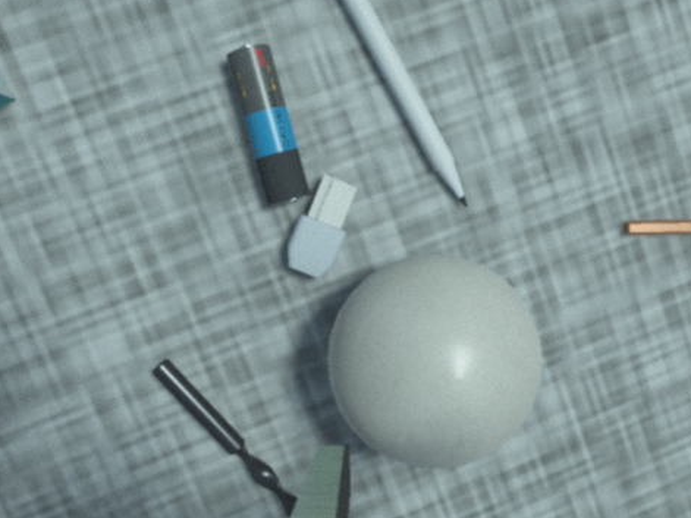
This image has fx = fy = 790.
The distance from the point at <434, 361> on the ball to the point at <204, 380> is 96 millimeters.
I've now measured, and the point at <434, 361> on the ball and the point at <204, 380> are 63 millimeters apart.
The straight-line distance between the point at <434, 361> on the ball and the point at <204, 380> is 63 millimeters.
